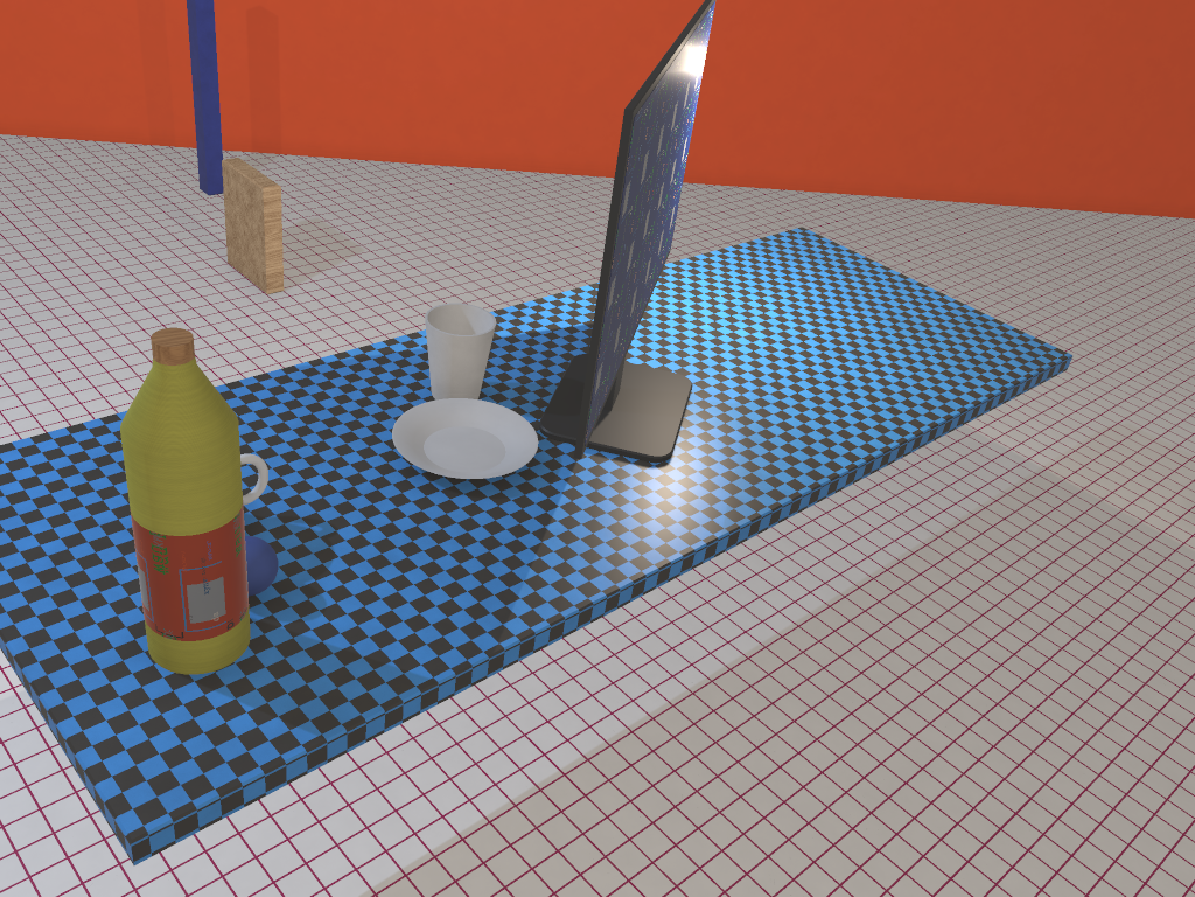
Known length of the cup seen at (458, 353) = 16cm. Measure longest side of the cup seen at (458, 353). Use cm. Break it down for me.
Actual size ≈ 16.0 cm (your figure)
So the length is 16.0 cm.
